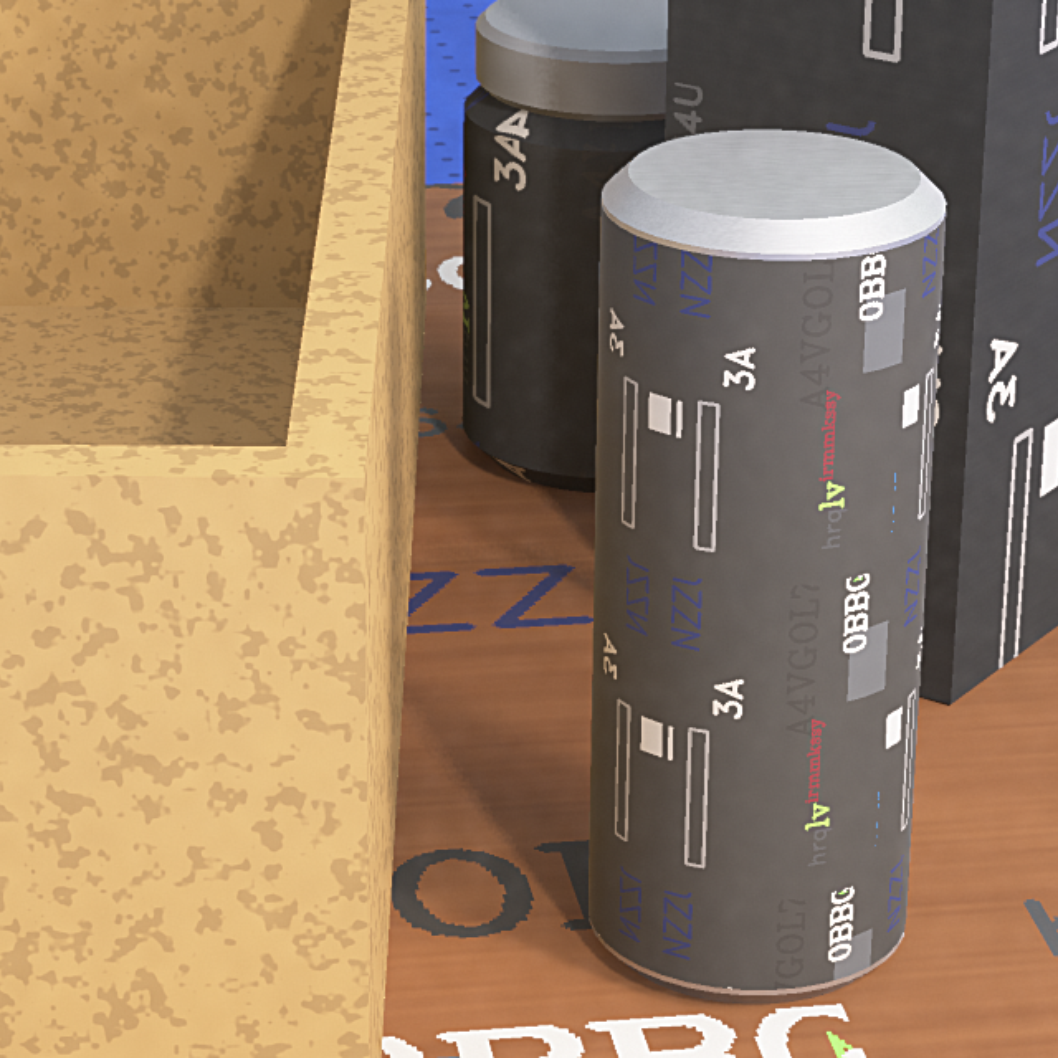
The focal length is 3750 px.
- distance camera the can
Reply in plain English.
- Depth: 573 millimetres.
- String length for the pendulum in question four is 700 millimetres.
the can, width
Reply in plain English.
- Just about 52 millimetres.
